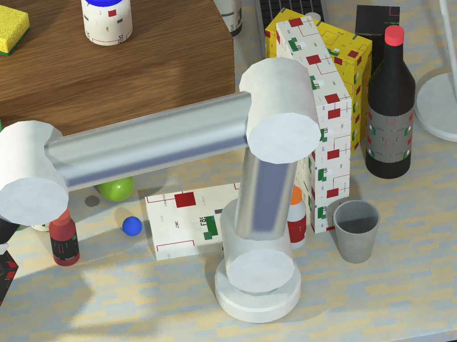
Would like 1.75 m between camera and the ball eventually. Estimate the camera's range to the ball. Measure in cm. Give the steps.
Physical size: about 3.1 cm
Edges: (122, 226), (141, 226)
Apparent size = 141 - 122 = 19 px
Focal length: about 1750 px
Depth = focal length * physical size / apparent size = 1750 * 3.1 / 19 = 285.5 cm
